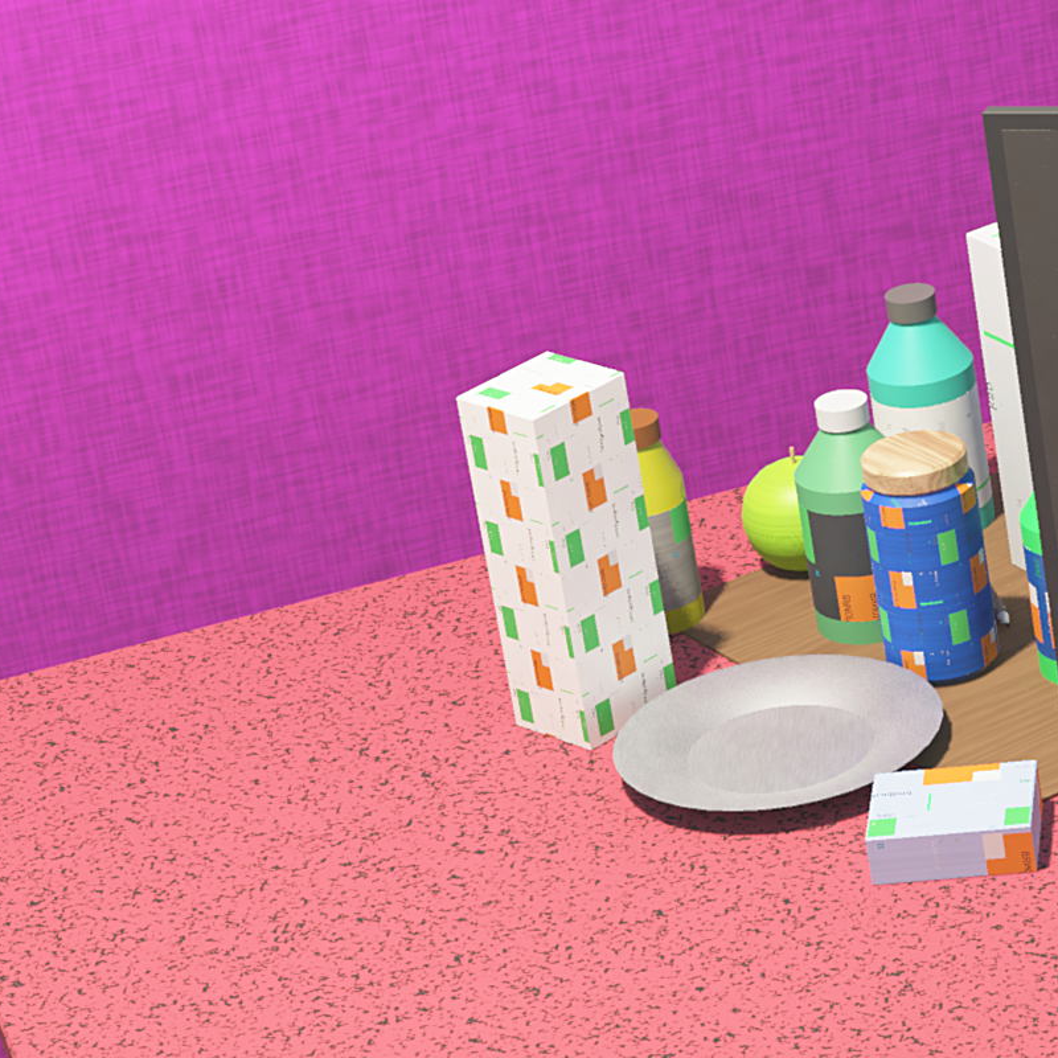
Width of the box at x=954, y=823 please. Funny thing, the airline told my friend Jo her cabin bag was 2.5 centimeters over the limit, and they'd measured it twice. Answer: Approximately 9 centimeters.
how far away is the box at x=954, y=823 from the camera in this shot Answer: Approximately 286 centimeters.
